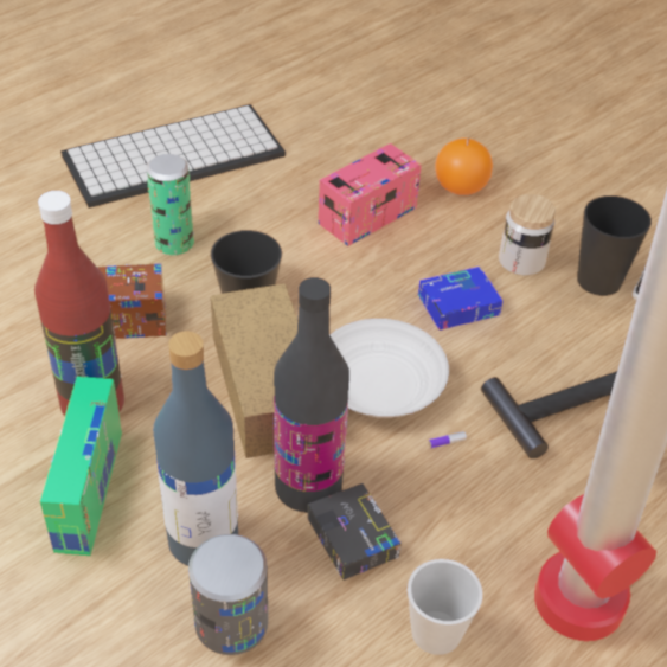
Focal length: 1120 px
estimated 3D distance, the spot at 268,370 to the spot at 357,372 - 14 centimetres
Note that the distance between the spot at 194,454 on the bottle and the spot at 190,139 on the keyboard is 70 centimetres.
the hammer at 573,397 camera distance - 123 centimetres
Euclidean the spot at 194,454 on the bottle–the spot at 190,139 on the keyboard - 70 centimetres
